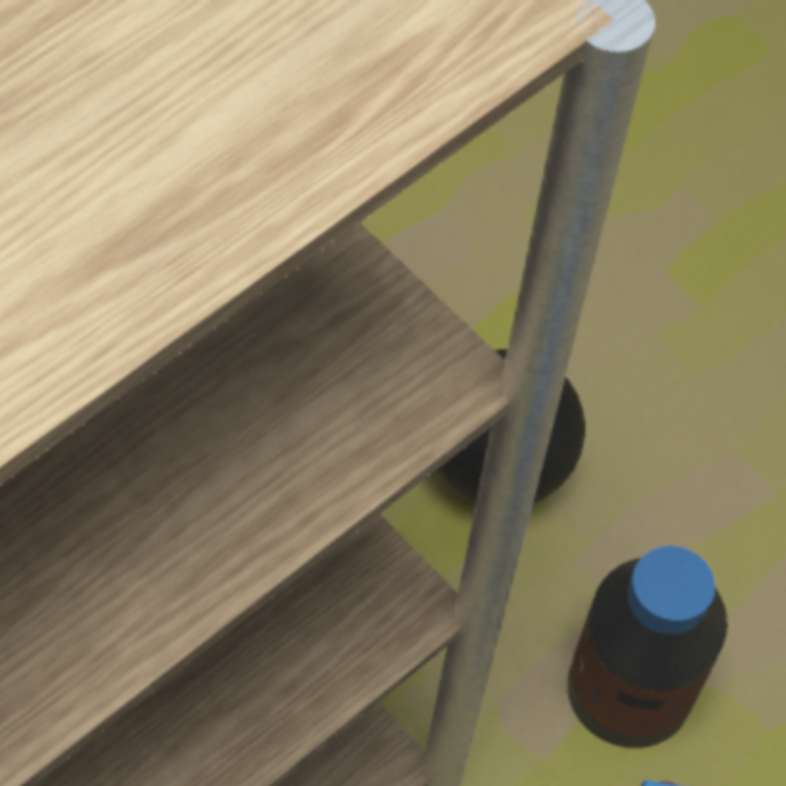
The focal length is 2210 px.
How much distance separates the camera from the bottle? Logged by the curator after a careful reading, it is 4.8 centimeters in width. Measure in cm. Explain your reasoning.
True size = 4.8 cm (given)
Endpoints: (588, 616), (707, 675)
Apparent size = √((707 - 588)² + (675 - 616)²) = 133 px
Depth = focal length · true size / apparent size = 2210 · 4.8 / 133 = 79.8 cm
